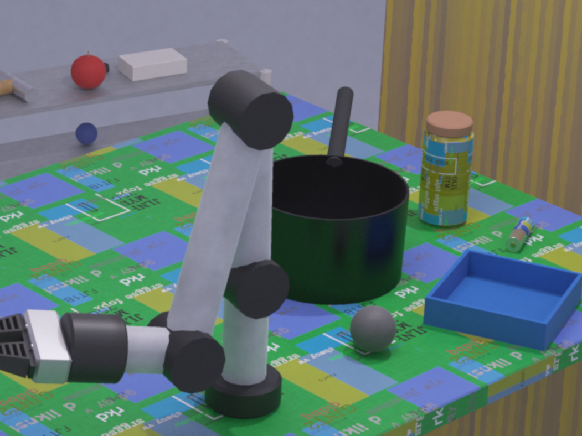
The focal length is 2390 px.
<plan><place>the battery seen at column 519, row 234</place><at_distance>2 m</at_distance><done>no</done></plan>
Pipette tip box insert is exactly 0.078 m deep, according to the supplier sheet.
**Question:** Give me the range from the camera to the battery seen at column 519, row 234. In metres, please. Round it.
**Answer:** 3.1

